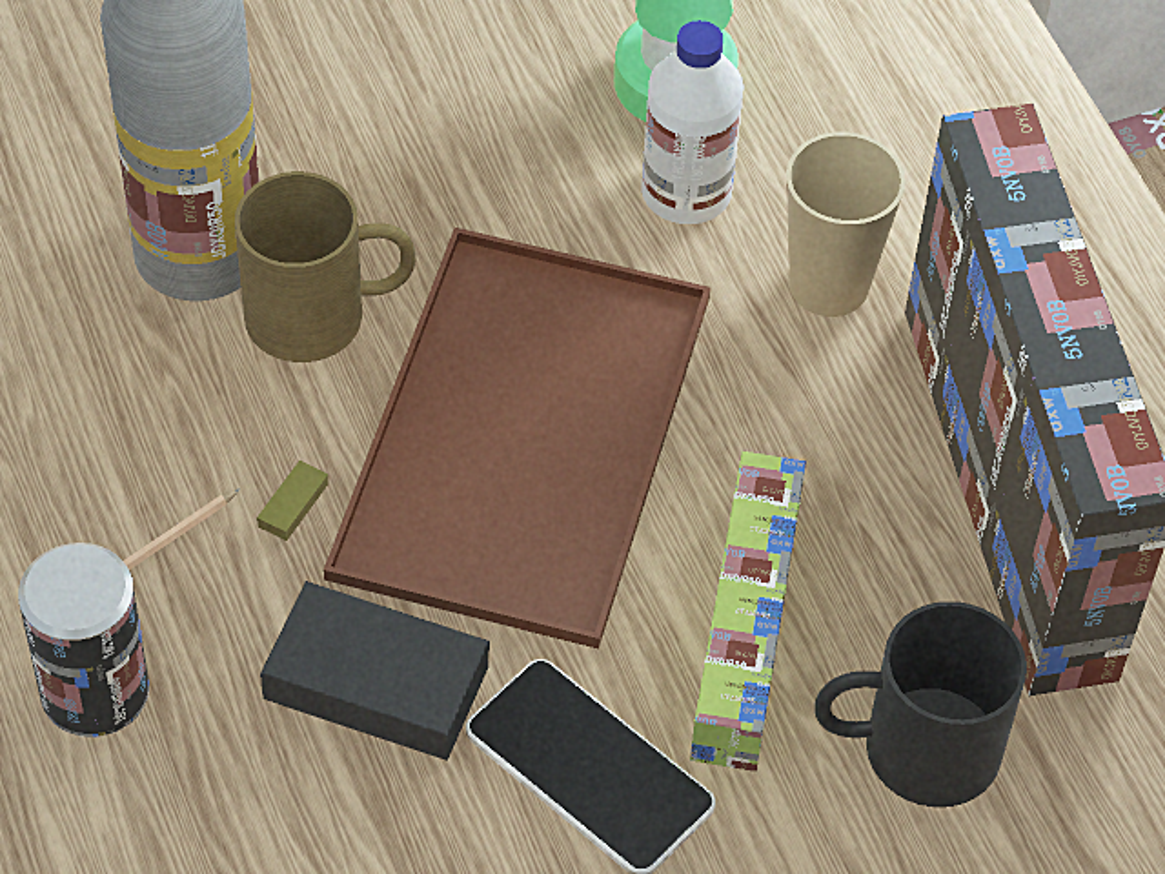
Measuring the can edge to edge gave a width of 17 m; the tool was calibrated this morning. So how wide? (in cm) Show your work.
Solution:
17 m can't be right, so I'll go by the picture.
Distance ≈ 182.6 cm
Endpoints: (30, 650), (139, 629)
Apparent size = √((139 - 30)² + (650 - 629)²) = 111 px
Focal length ≈ 3130 px
Real size = distance · apparent size / focal length = 182.6 · 111 / 3130 = 6.5 cm
